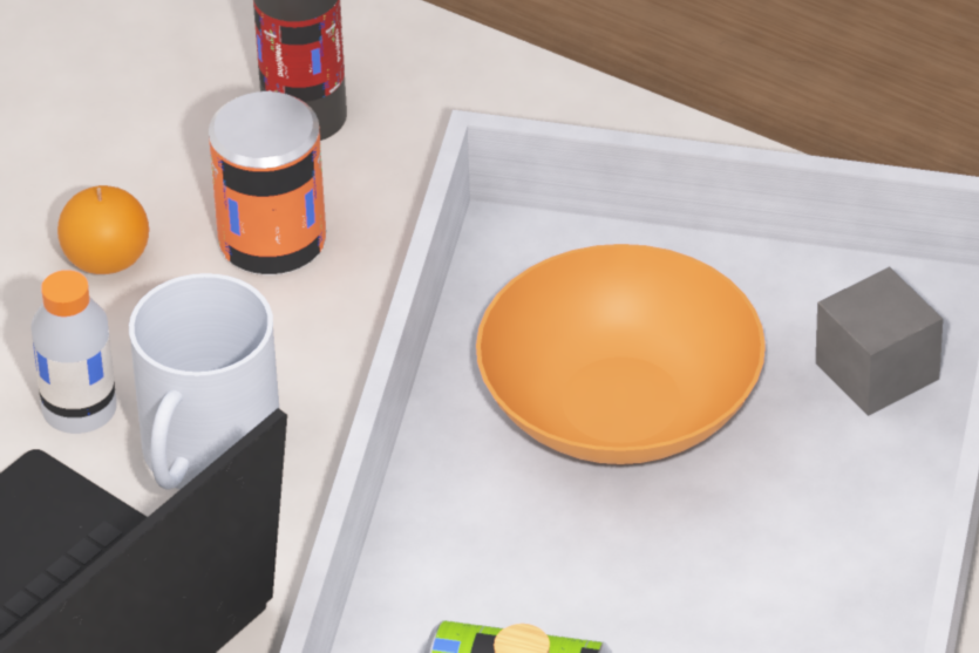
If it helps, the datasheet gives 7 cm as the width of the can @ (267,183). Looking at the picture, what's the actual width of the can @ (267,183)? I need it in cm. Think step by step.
Real size = 7.0 cm (given)
Answer: 7.0 cm
